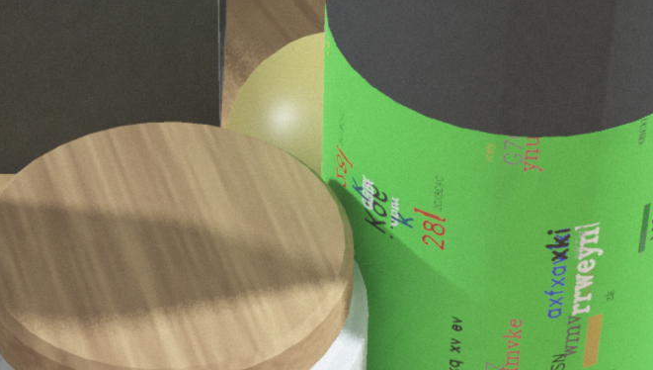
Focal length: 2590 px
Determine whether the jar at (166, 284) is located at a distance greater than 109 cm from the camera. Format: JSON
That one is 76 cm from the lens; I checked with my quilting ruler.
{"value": false}

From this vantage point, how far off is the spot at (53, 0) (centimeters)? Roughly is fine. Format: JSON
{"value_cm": 100}

